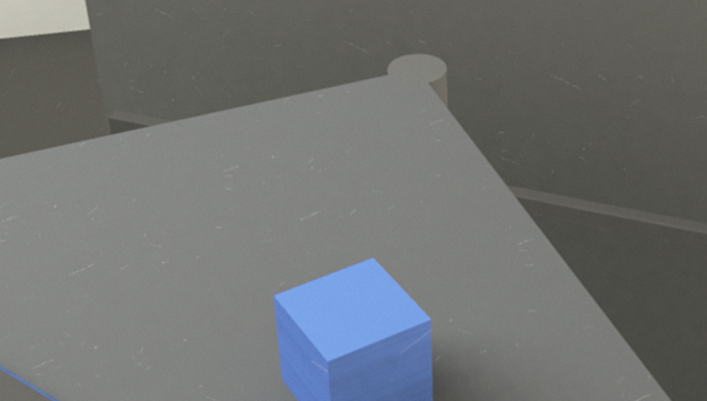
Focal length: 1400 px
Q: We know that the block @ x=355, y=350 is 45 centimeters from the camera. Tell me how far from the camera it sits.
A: 45 centimeters
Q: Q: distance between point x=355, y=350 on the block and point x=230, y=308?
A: 9.3 centimeters
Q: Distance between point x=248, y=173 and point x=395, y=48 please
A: 64 centimeters
